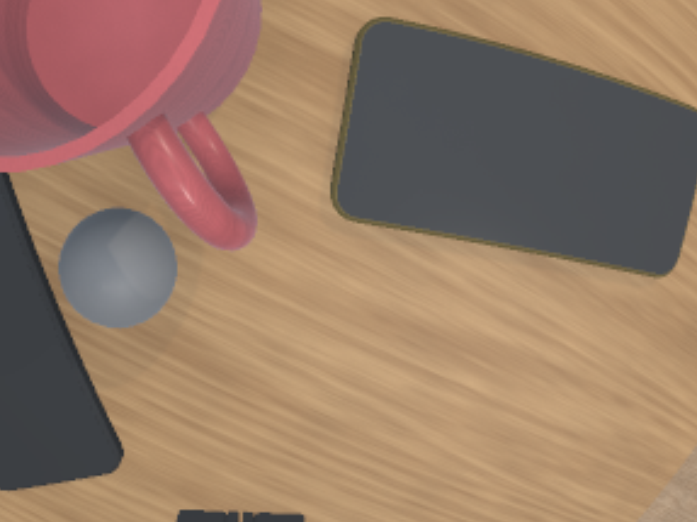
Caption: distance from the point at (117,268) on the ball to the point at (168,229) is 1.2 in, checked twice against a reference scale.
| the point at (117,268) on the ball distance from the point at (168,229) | 1.2 in |
